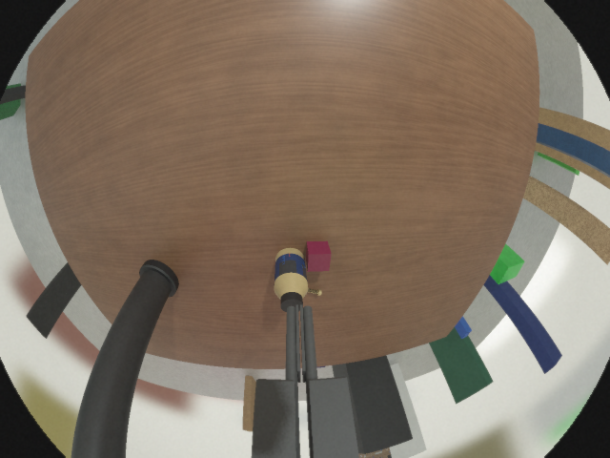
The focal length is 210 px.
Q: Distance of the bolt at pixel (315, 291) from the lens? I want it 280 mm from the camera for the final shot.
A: 377 mm
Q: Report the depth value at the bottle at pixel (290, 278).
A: 271 mm
